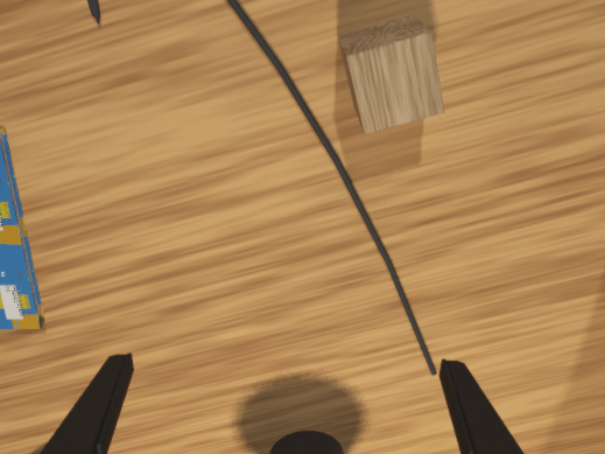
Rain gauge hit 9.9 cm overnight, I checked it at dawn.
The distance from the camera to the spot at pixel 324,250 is 40.1 cm.
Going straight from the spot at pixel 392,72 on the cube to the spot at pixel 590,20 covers 11.9 cm.
